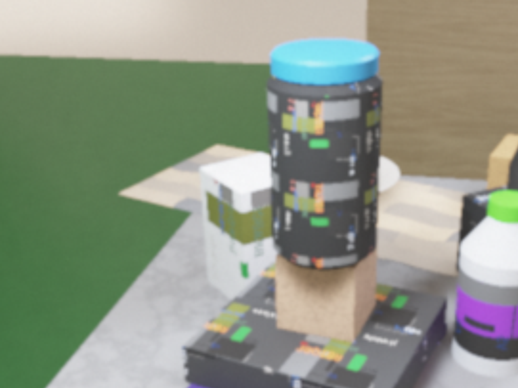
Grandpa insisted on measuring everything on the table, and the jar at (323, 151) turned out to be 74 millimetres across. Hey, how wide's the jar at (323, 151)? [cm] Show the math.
True span ~ 7.4 cm (your figure)
No estimate is needed, so the answer is 7.4 cm.
